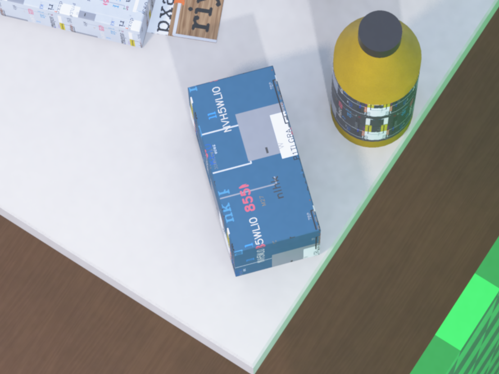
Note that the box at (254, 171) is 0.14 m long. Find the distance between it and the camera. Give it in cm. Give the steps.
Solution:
Real span ≈ 14.0 cm, as given
Endpoints: (228, 77), (281, 264)
Span in the image = √((281 − 228)² + (264 − 77)²) = 194 px
Focal length ≈ 2530 px
Distance = focal length × real span / span in the image = 2530 × 14.0 / 194 = 182.6 cm
